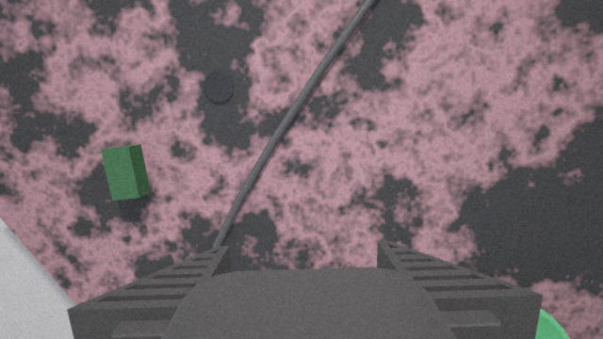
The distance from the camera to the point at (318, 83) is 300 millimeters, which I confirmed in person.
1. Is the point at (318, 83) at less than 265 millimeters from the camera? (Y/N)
N
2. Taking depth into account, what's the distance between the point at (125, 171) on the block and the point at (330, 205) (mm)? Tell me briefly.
190 millimeters
